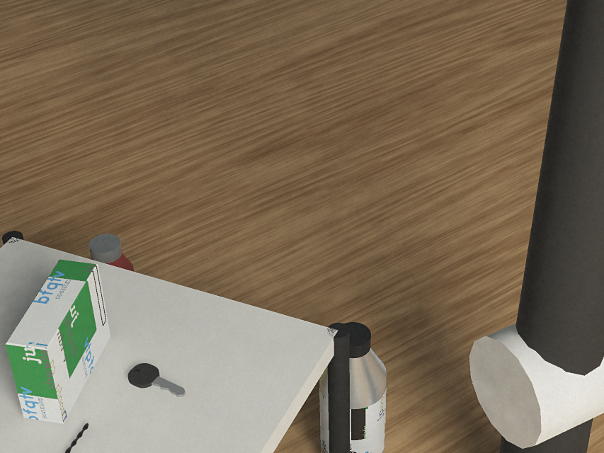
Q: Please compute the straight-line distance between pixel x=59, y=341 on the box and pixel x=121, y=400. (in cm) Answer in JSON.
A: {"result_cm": 7}
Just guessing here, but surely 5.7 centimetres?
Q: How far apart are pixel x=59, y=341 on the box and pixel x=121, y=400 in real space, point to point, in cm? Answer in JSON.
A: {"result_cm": 7}
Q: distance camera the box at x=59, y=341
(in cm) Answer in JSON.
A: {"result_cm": 74.1}
